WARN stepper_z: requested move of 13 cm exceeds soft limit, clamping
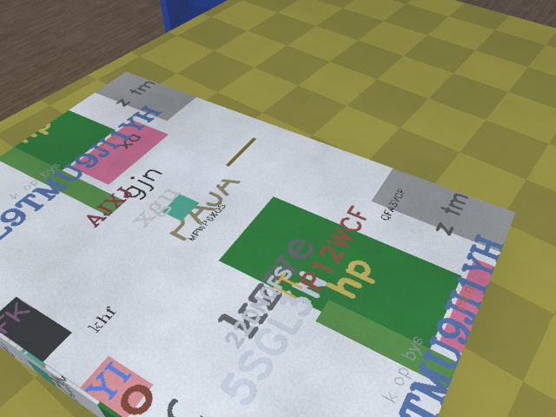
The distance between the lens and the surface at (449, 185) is 23.7 cm.
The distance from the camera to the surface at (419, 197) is 20.8 cm.
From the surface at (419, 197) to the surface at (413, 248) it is 2.7 cm.
